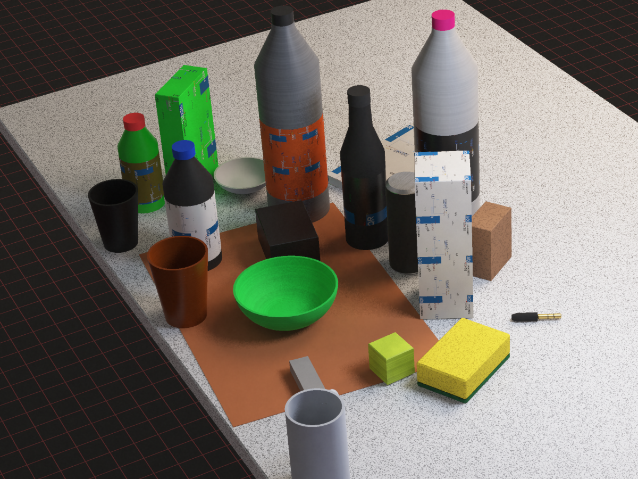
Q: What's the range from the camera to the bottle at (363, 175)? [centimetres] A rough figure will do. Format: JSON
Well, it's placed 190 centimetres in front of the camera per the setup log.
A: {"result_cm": 190}
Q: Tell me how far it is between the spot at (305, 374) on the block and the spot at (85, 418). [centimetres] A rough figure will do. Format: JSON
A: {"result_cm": 98}
